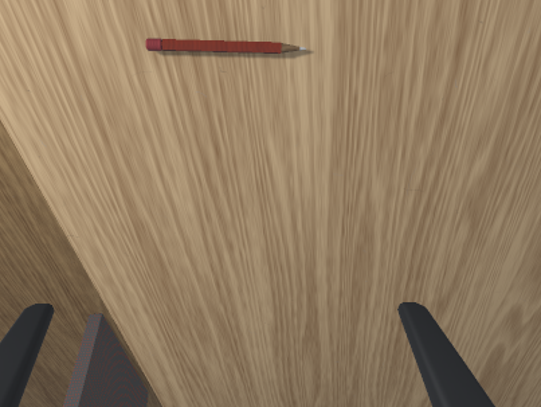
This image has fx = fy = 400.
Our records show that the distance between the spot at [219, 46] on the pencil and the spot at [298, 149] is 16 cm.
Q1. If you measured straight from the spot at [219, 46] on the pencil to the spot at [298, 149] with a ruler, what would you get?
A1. 16 cm

